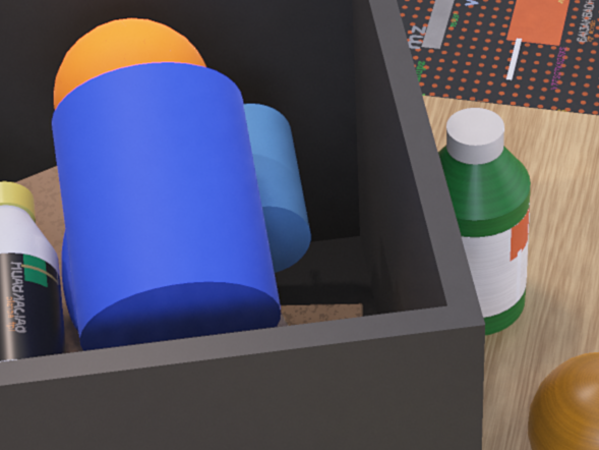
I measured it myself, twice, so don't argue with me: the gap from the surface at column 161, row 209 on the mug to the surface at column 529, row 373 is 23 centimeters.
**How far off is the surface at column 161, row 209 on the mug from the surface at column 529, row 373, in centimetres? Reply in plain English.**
No need to estimate: it's 23 centimeters.

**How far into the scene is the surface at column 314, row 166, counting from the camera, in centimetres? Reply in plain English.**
83.2 centimeters from the camera.

